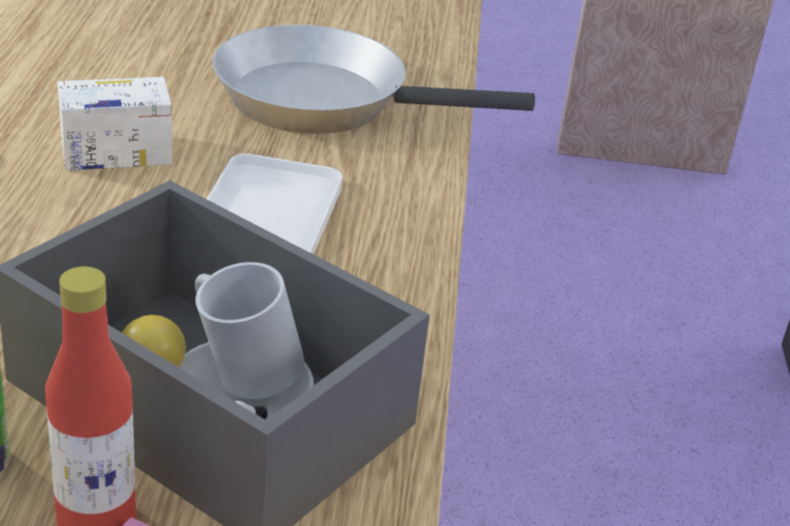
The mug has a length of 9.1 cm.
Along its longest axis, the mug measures 9.1 cm.
